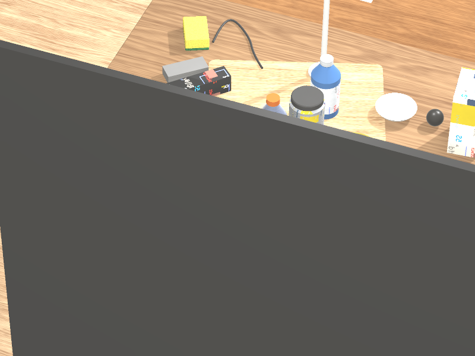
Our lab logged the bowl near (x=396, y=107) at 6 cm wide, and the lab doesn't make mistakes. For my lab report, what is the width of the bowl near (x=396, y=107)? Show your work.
True size ~ 6.0 cm (your figure)
There's nothing to calculate: the width is 6.0 cm.
